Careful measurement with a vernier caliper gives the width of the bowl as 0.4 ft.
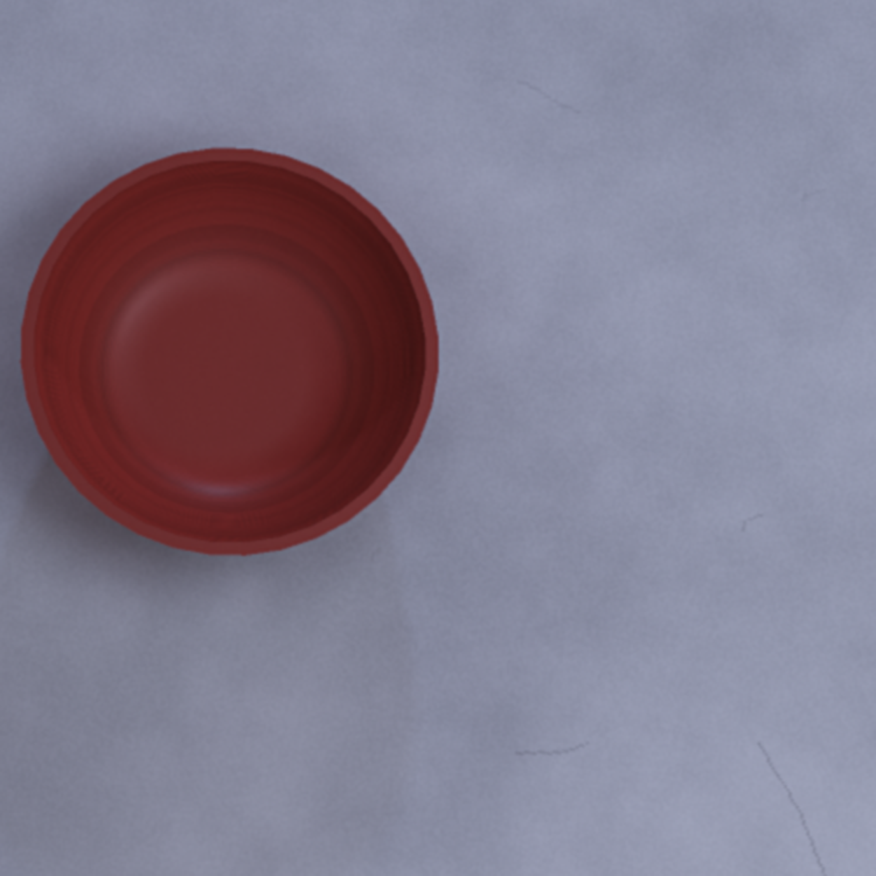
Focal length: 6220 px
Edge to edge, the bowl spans 0.4 ft.
